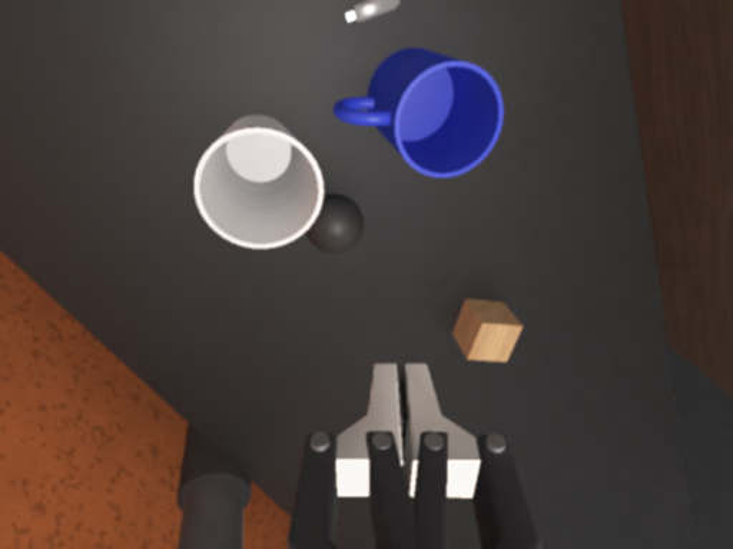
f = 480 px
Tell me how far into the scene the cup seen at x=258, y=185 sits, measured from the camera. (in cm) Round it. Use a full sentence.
Relative to the camera, the cup seen at x=258, y=185 sits at a depth of 42 cm.

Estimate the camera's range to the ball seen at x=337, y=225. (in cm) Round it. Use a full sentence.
The scene depth at the ball seen at x=337, y=225 is 41 cm.

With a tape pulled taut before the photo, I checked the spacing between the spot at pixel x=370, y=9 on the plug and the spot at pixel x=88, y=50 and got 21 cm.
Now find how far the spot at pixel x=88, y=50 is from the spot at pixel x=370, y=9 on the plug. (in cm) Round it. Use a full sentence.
Going straight from the spot at pixel x=370, y=9 on the plug to the spot at pixel x=88, y=50 covers 21 cm.

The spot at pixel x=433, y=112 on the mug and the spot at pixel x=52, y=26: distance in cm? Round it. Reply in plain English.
Straight-line distance, the spot at pixel x=433, y=112 on the mug to the spot at pixel x=52, y=26: 29 cm.

